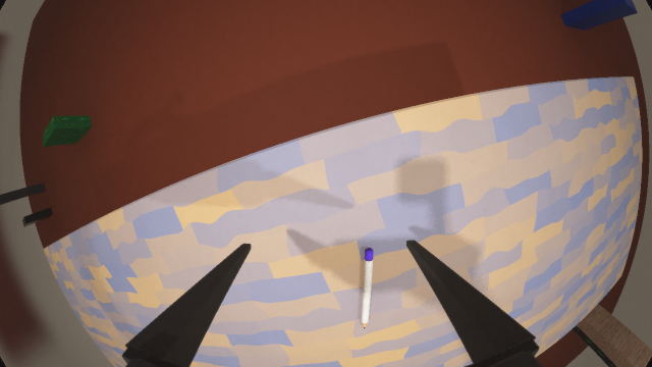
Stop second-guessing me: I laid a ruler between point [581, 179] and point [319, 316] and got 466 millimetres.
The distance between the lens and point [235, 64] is 1139 millimetres.
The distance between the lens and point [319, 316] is 260 millimetres.
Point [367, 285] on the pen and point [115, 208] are 2156 millimetres apart.
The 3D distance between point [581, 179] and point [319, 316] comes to 466 millimetres.
